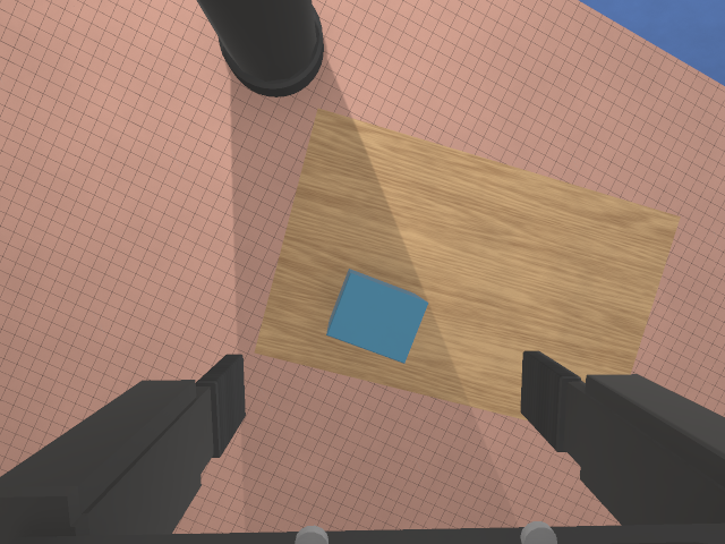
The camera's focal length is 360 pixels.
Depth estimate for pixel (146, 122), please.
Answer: 326 mm
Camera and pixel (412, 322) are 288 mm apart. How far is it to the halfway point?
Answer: 144 mm
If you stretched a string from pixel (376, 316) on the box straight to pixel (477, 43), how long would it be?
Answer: 273 mm
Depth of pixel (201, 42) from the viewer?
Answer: 323 mm
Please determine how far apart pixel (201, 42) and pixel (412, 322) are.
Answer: 312 mm
